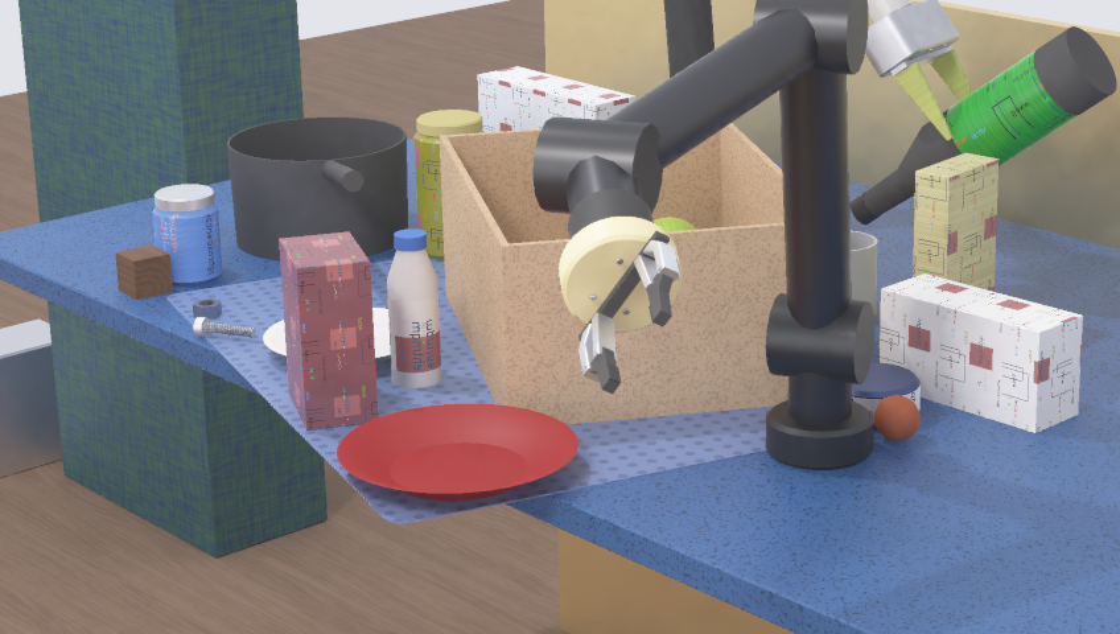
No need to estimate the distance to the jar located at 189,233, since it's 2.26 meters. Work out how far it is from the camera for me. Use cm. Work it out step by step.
Distance from the camera = 226.0 cm (given)
Answer: 226.0 cm
